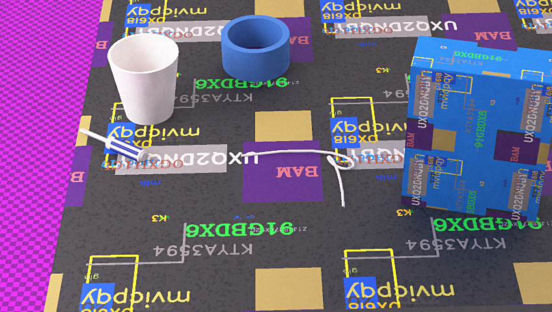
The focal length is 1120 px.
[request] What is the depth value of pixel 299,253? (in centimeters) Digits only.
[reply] 128
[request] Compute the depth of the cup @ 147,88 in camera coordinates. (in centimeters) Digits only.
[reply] 141
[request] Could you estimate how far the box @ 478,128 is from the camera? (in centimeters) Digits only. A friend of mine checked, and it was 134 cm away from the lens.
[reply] 134
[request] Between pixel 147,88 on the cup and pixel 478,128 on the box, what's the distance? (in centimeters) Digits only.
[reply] 46
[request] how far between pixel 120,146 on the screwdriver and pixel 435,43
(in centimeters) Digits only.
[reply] 46
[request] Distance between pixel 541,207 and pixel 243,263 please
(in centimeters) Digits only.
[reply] 39
